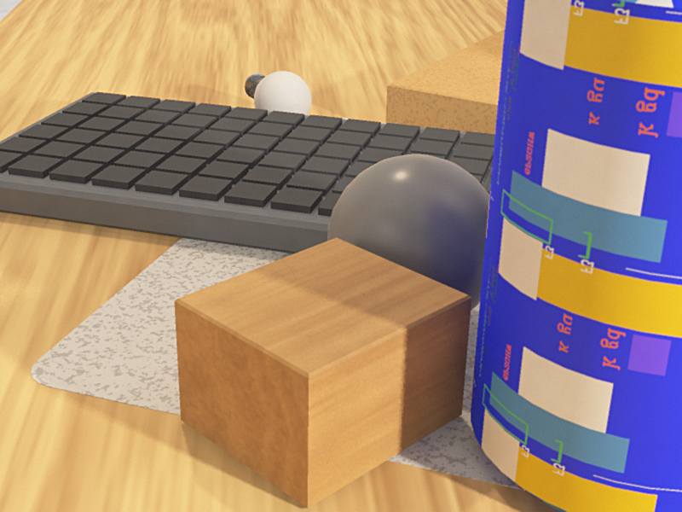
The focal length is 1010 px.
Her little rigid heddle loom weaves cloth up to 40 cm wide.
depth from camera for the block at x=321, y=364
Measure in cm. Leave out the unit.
23.6
